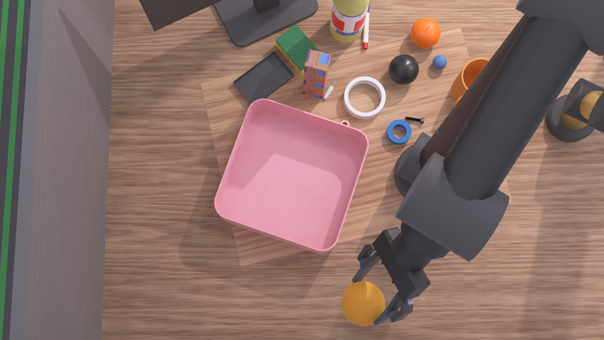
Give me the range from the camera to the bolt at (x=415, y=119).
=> Maybe 1.579 meters.
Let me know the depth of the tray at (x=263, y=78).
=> About 1.598 meters from the camera.
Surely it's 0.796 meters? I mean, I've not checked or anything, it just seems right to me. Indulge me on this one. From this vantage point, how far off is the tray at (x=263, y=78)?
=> 1.598 meters or so.
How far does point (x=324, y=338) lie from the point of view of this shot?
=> It's 1.494 meters away.
